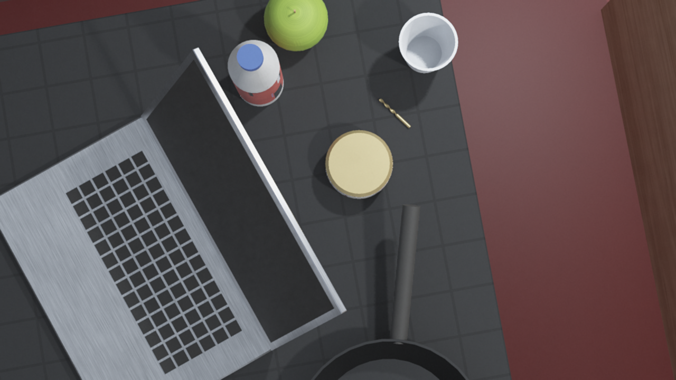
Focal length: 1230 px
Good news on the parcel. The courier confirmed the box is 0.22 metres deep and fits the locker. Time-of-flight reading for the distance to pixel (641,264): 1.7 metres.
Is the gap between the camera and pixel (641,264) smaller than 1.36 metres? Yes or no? no
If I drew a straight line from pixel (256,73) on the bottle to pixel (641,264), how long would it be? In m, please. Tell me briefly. Straight line: 0.79 metres.
